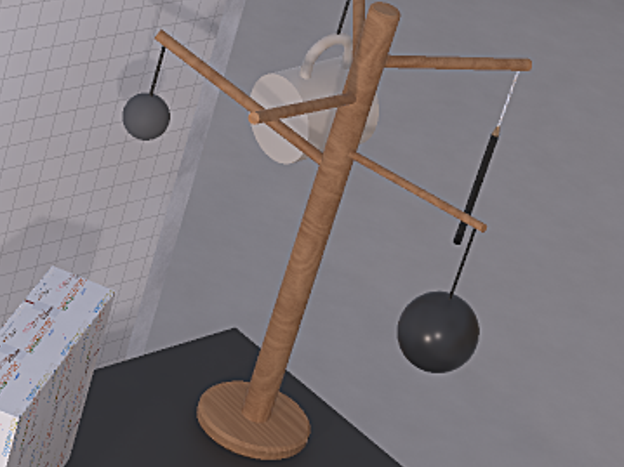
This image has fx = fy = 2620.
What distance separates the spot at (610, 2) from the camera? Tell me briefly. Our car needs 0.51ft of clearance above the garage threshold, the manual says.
Somewhere near 16.6ft.
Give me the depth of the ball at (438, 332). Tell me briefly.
Looks like 6.8ft.
